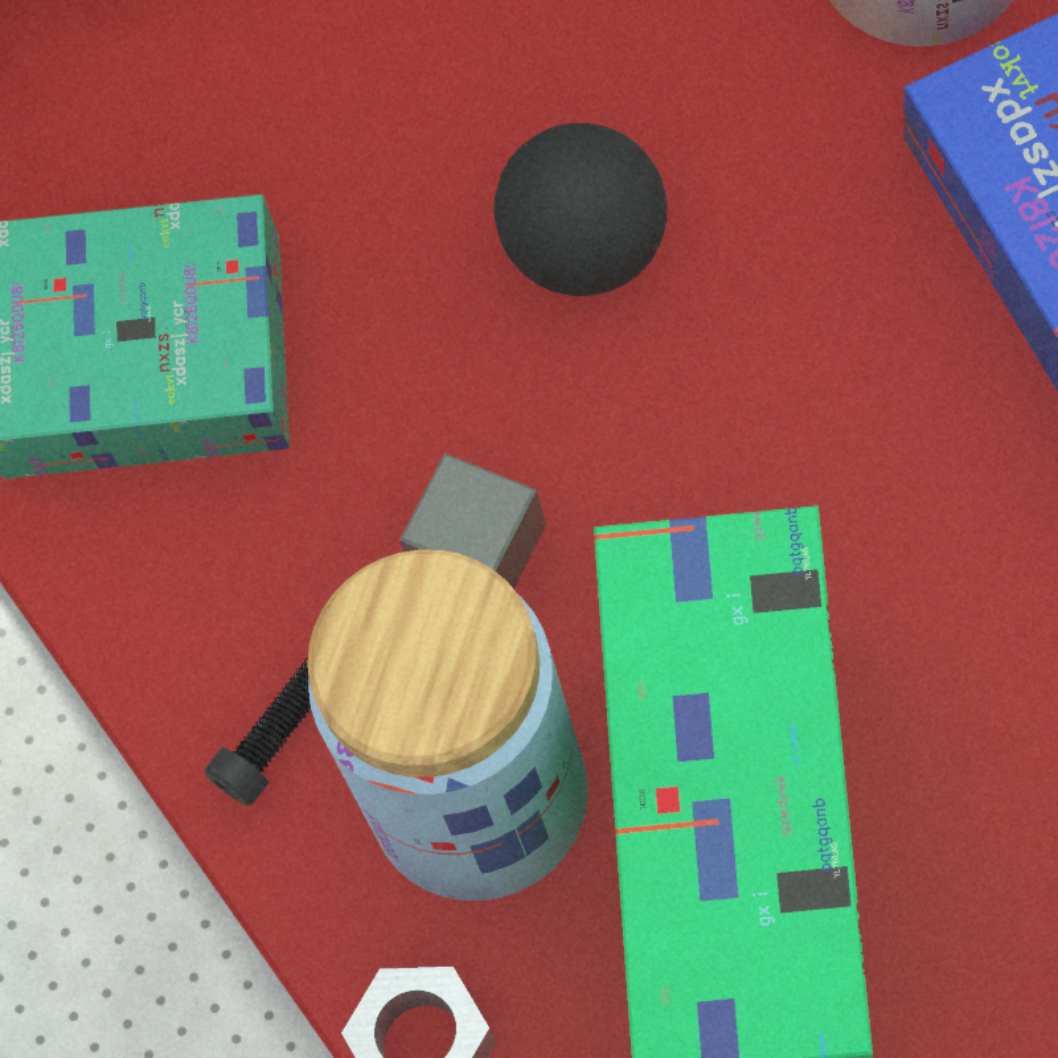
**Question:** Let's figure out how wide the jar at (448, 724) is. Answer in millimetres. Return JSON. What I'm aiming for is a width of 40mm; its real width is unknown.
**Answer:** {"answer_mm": 65}

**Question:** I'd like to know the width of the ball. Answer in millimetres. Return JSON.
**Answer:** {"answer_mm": 56}

